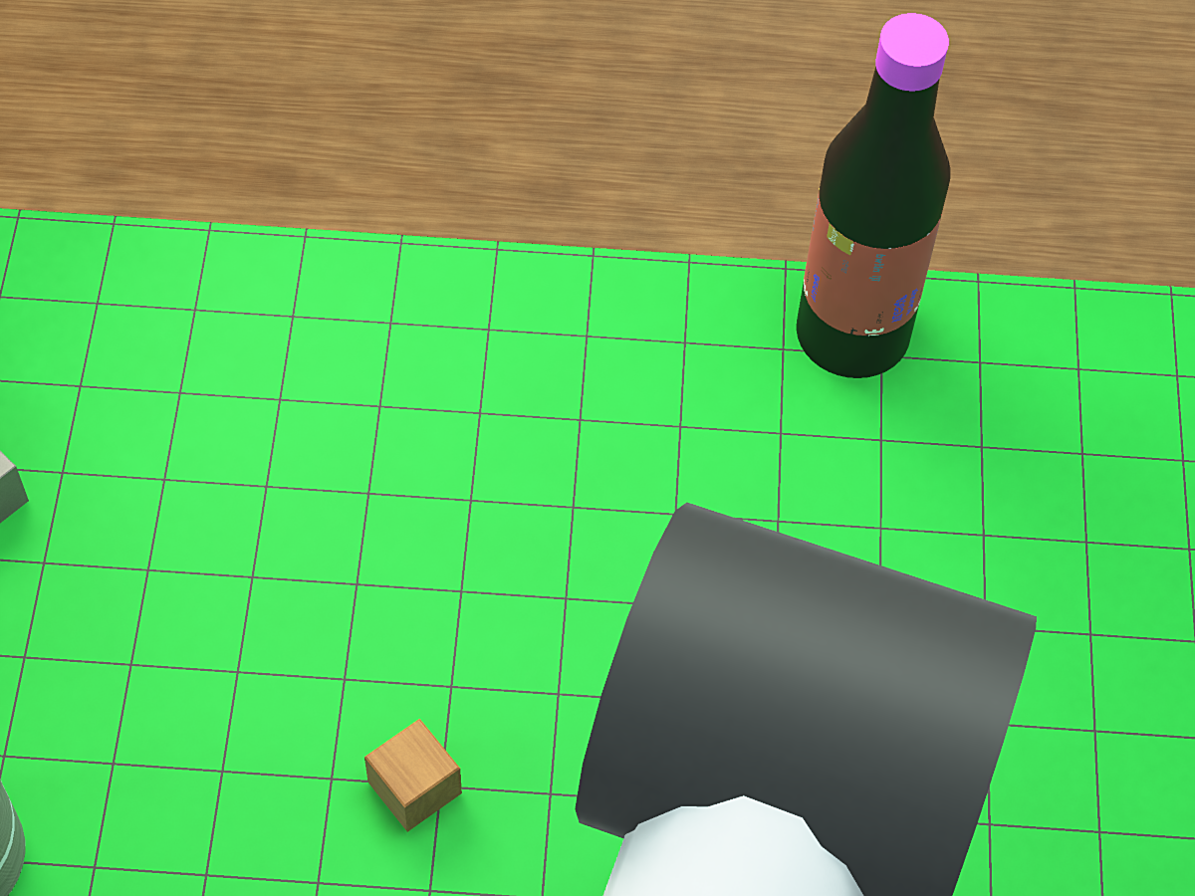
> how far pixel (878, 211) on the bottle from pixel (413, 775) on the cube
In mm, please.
337
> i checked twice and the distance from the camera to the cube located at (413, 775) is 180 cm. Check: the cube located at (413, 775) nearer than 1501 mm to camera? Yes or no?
no
